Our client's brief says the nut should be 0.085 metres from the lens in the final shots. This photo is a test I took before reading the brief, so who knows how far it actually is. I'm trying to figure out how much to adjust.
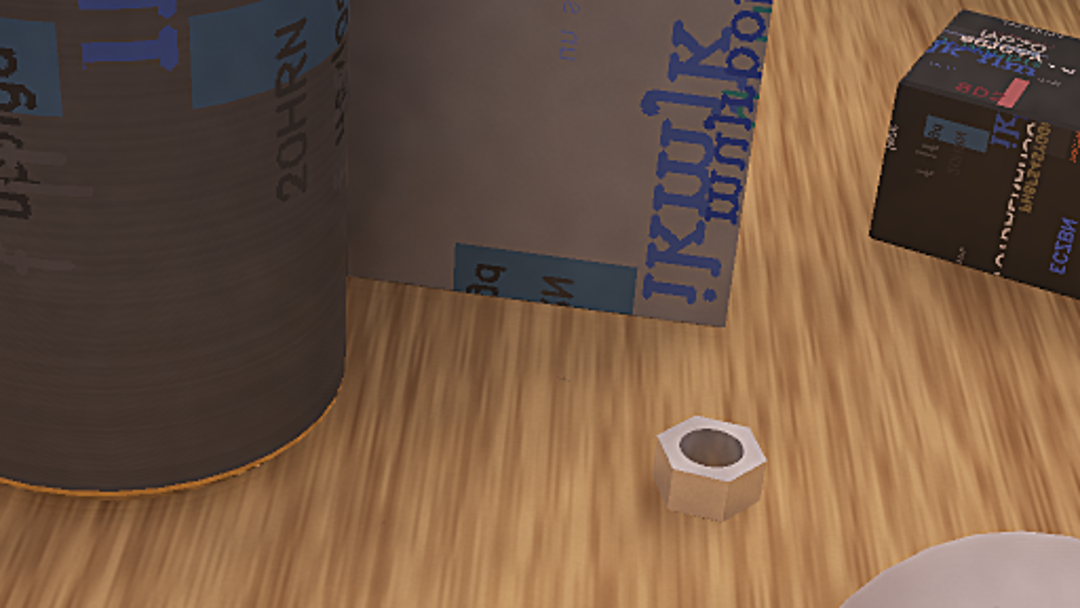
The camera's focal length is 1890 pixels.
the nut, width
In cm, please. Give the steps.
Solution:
Distance from the camera ≈ 30.8 cm
Opposite edges: (655, 459), (763, 478)
Size in pixels = √((763 − 655)² + (478 − 459)²) = 110 px
True size = distance from the camera × size in pixels / focal length = 30.8 × 110 / 1890 = 1.8 cm
